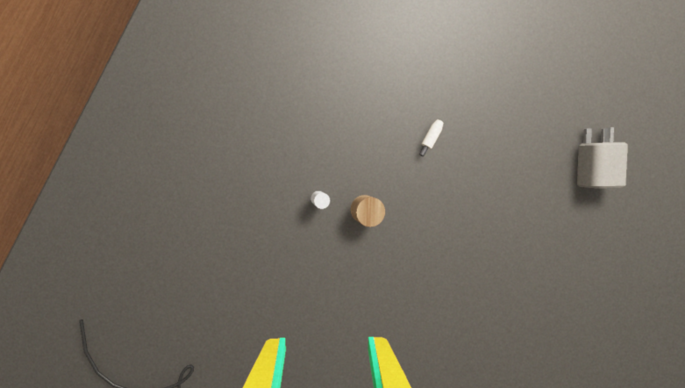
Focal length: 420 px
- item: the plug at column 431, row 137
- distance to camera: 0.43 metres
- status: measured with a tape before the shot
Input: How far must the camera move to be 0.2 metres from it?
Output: 0.23 metres
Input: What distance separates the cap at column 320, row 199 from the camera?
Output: 0.398 metres
